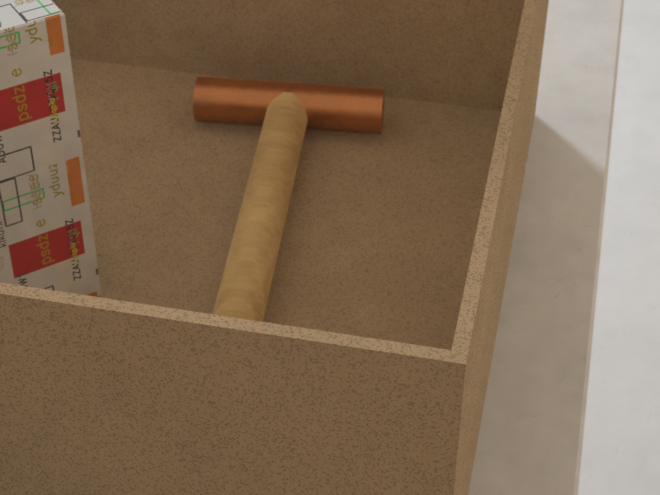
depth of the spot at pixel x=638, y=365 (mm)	1598
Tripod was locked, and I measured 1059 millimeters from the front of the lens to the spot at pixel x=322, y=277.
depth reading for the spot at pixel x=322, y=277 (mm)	1059
